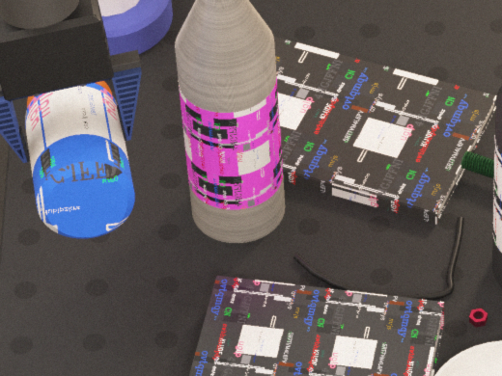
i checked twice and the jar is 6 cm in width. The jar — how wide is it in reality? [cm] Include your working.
Actual size ≈ 6.0 cm (as stated)
There's nothing to calculate: the width is 6.0 cm.
